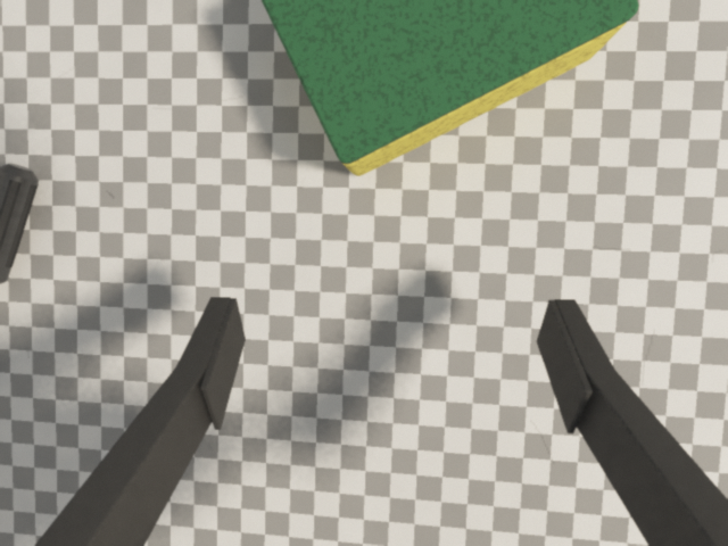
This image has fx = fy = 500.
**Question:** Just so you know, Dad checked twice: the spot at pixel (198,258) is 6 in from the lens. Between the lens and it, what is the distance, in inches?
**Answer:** 6 in

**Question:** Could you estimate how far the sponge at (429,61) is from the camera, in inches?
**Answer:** 4.4 in

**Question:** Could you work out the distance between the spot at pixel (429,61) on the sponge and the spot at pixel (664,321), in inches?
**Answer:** 3.8 in

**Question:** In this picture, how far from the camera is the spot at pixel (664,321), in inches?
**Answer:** 5.5 in

